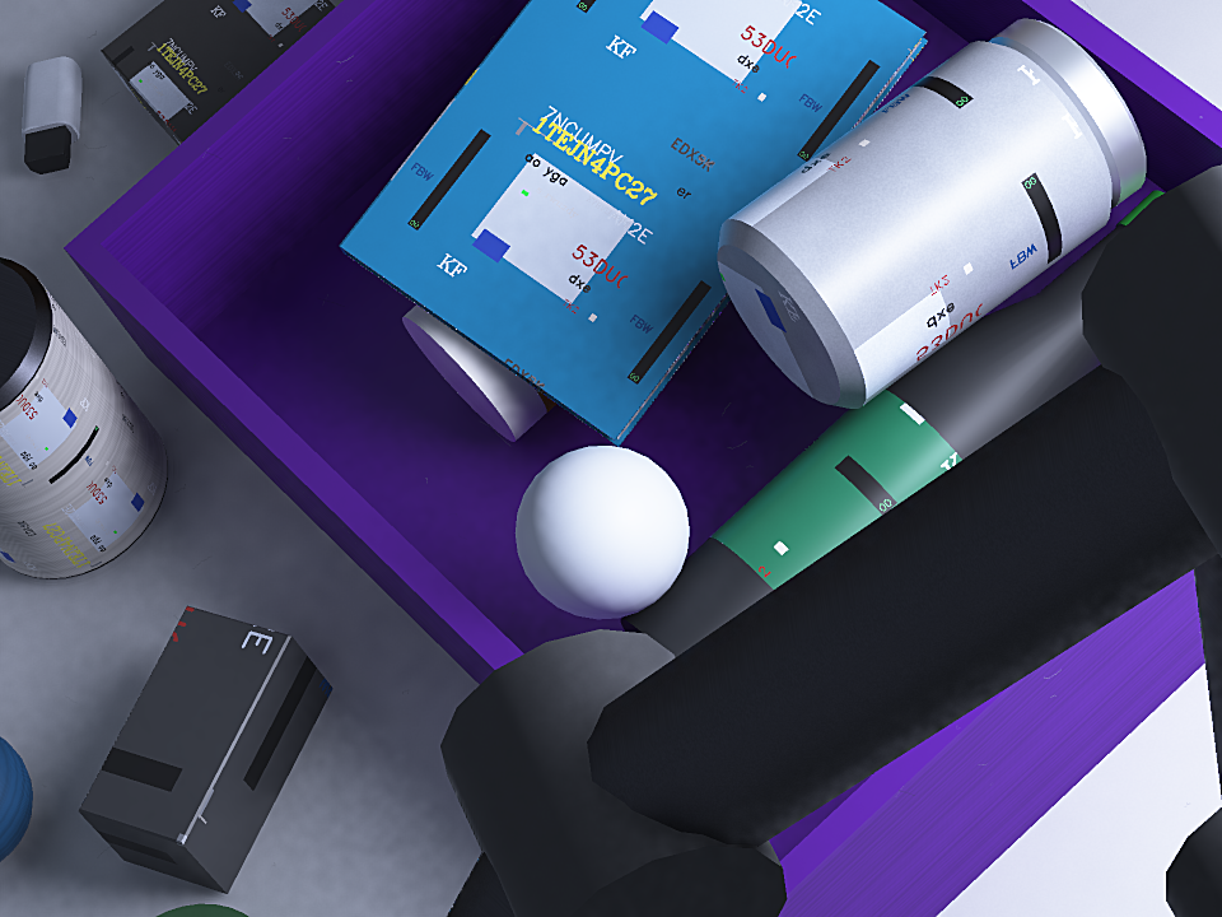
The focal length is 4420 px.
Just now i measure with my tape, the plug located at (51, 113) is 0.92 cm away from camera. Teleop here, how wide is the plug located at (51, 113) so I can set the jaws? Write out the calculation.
0.92 cm can't be right, so I'll go by the picture.
Distance ~ 170.8 cm
Opposite edges: (24, 114), (80, 117)
Span in pixels = sqrt((80 - 24)**2 + (117 - 114)**2) = 56 px
Real span = distance * span in pixels / focal length = 170.8 * 56 / 4420 = 2.2 cm
